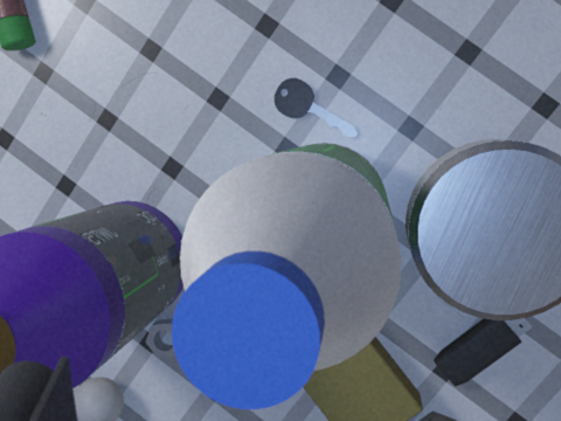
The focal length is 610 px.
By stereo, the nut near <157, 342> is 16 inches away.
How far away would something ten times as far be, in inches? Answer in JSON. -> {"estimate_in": 160}
